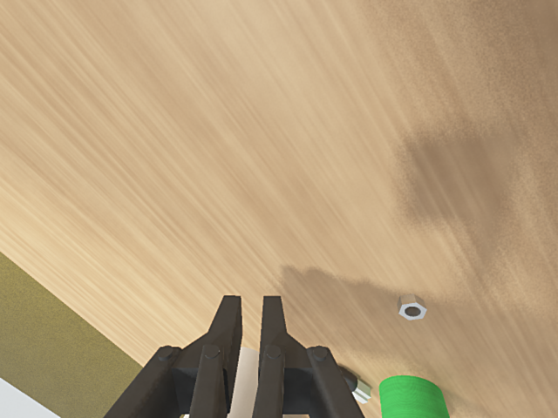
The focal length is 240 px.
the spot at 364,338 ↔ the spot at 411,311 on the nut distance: 0.042 metres
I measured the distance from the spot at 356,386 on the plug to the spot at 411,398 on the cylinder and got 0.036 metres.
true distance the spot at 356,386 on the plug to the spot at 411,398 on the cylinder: 0.036 metres
